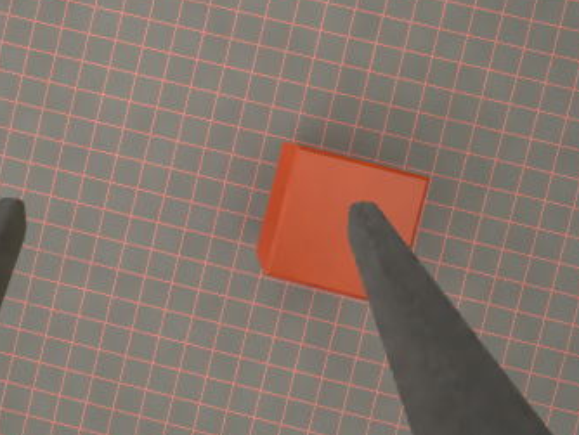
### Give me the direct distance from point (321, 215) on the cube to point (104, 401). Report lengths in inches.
4.1

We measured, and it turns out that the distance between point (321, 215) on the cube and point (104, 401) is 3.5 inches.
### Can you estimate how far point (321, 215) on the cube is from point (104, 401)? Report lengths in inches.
3.5

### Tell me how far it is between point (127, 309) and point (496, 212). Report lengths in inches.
4.3

